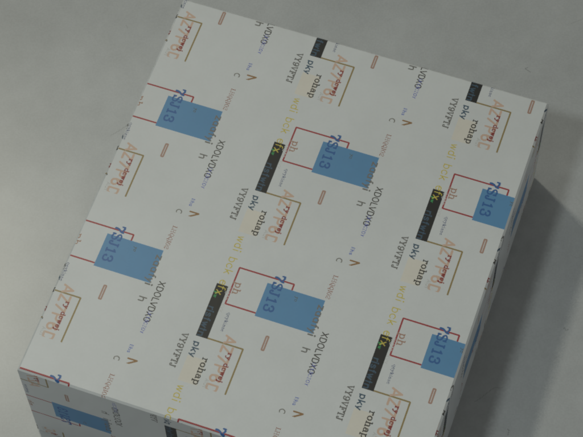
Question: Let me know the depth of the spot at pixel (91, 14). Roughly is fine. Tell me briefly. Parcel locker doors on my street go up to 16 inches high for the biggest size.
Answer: 35 inches.

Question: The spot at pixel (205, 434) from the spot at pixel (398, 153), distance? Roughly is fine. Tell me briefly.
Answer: Just about 6 inches.

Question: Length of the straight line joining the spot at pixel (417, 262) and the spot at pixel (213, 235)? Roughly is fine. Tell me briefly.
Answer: About 3 inches, straight-line.

